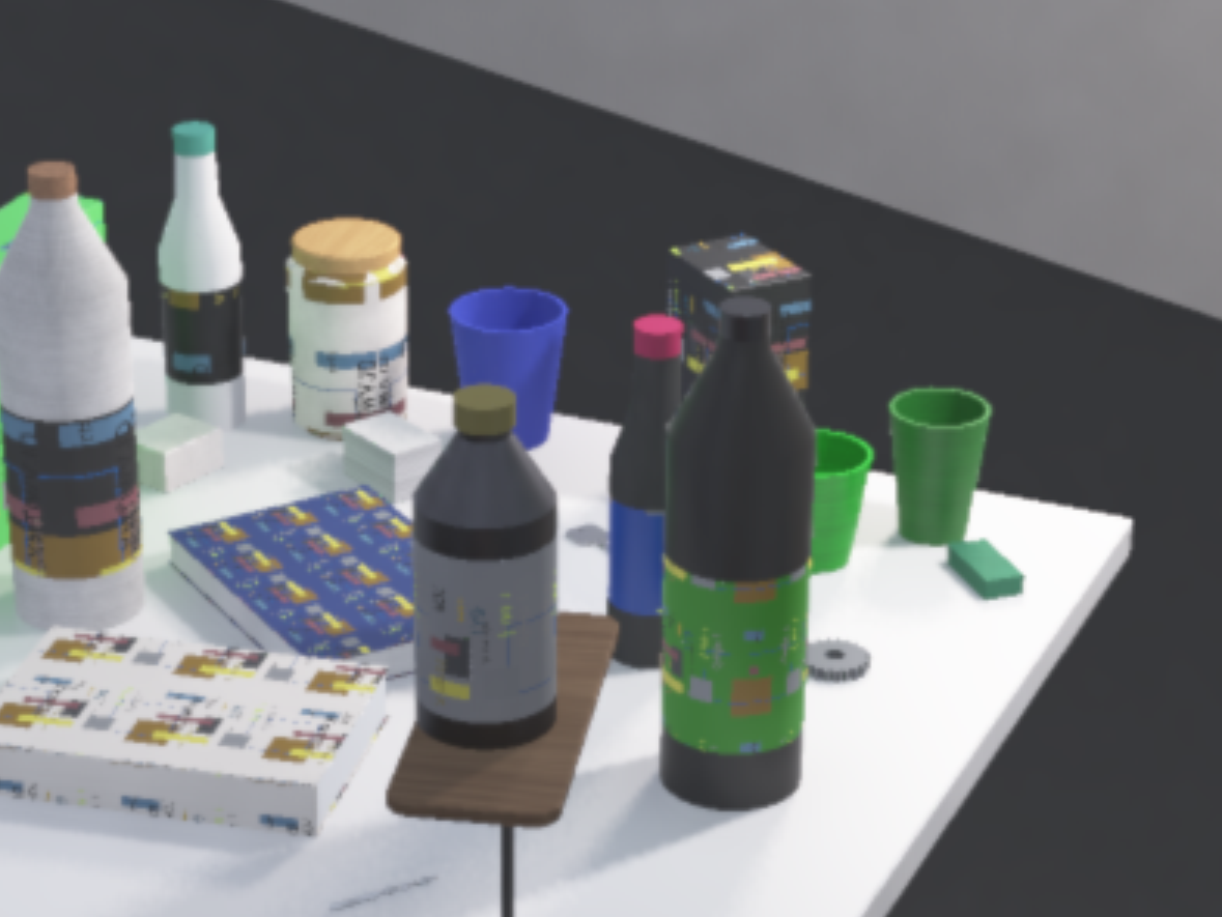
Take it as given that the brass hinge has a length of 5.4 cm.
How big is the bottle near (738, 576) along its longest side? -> 32 cm
